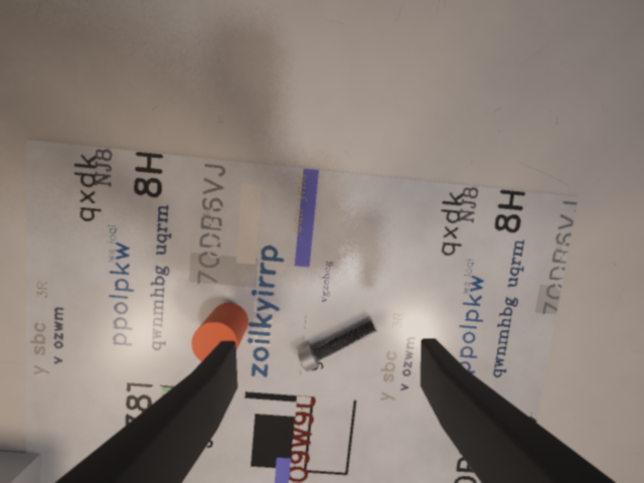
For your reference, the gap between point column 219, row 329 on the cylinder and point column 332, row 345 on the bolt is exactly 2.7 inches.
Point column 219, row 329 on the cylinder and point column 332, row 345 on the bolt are 2.7 inches apart.
